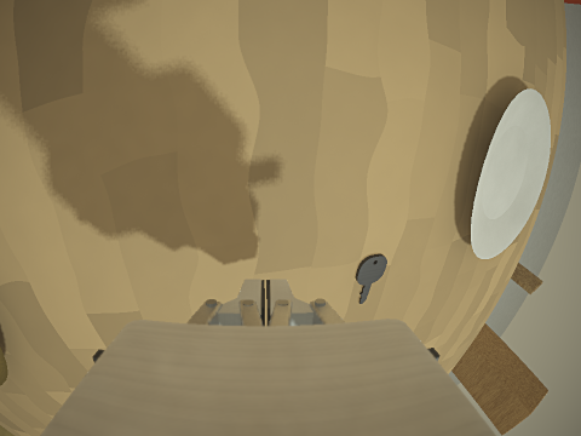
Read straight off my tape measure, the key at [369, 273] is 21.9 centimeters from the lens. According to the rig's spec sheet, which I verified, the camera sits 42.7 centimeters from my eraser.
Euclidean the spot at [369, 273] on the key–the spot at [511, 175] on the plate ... 21.4 centimeters
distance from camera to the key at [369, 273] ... 21.9 centimeters
